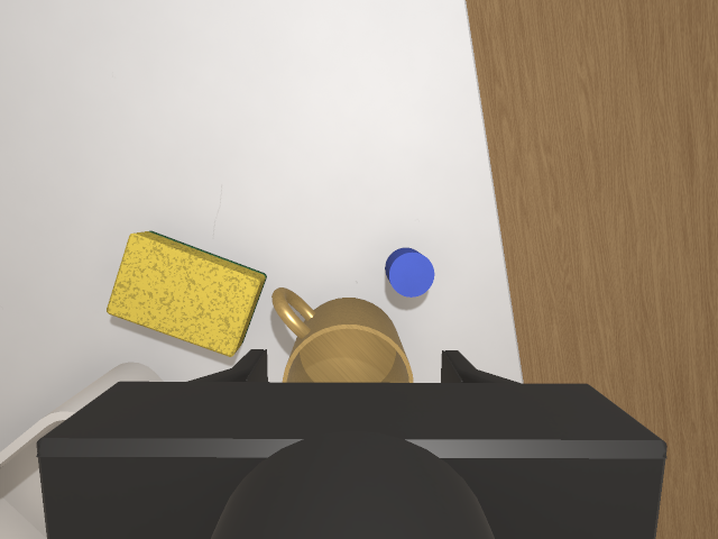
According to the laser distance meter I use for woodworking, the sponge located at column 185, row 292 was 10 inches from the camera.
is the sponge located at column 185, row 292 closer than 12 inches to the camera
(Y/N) Y
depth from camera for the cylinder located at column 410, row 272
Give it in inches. 10 inches
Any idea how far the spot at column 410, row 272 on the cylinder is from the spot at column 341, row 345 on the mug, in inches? 2.9 inches
